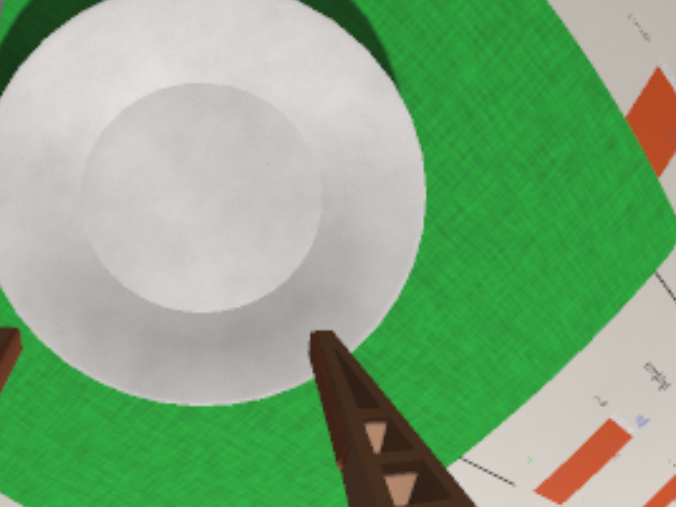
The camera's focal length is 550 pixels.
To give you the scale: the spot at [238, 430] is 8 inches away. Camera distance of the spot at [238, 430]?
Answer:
8 inches
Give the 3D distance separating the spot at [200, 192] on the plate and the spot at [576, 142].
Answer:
5 inches
